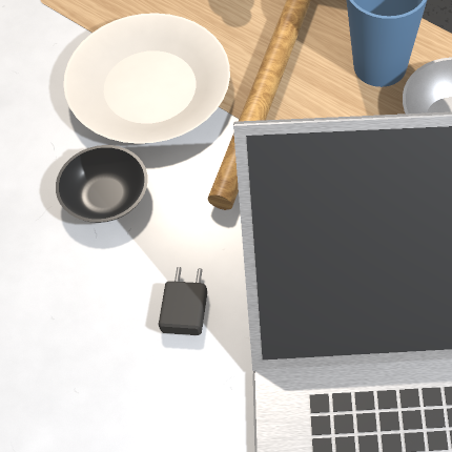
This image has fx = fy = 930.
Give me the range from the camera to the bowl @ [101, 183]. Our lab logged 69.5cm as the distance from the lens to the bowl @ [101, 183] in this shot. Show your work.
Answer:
Distance ≈ 69.5 cm (given)
So the depth is 69.5 cm.
